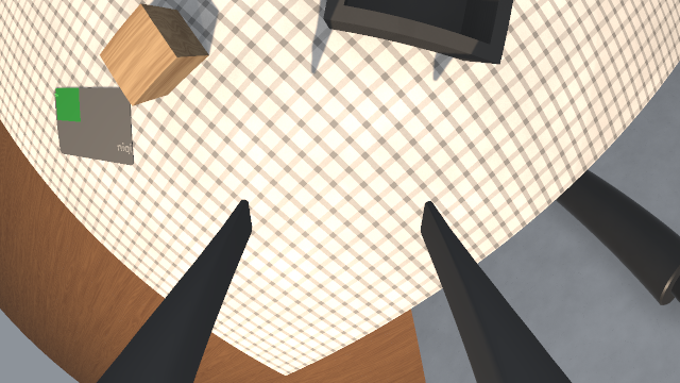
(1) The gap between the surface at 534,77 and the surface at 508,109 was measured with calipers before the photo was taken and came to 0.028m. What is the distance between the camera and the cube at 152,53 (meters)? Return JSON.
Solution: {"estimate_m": 0.116}
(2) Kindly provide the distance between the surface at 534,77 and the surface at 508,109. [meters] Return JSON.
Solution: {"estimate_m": 0.028}
